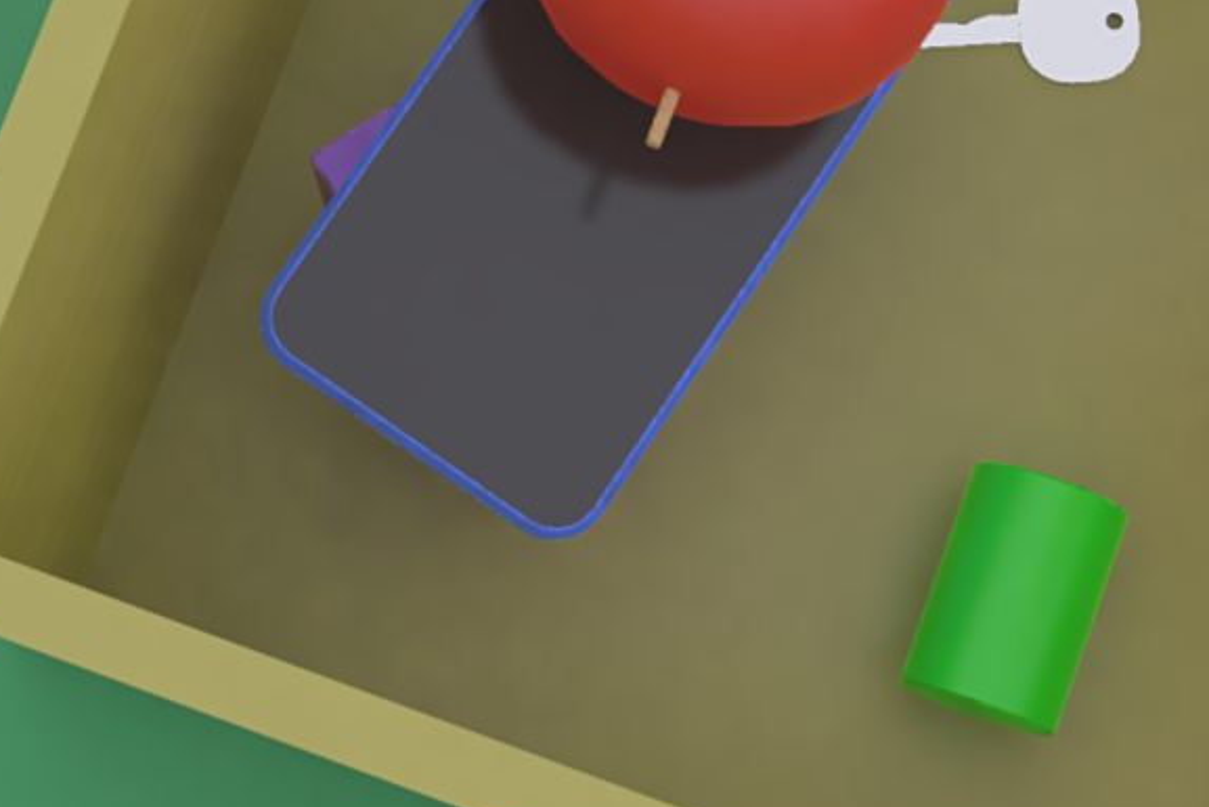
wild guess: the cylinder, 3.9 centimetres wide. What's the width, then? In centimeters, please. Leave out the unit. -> 3.2
